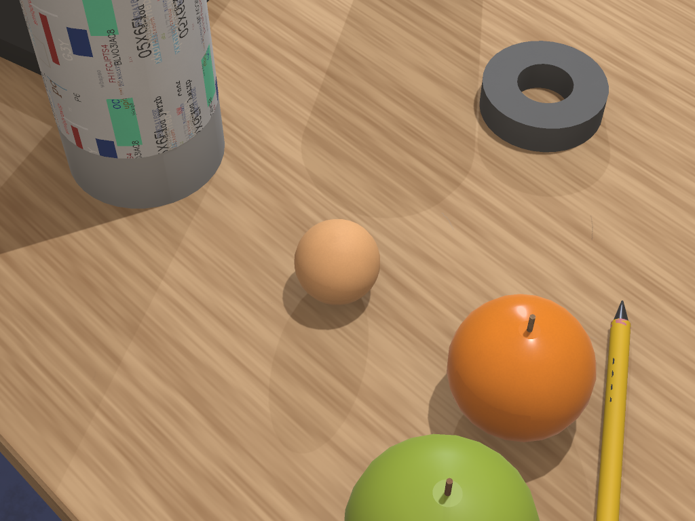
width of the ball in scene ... 4.1 centimeters
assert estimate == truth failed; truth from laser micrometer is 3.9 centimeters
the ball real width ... 3.9 centimeters
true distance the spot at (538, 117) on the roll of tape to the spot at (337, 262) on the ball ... 15.2 centimeters
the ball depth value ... 50.1 centimeters
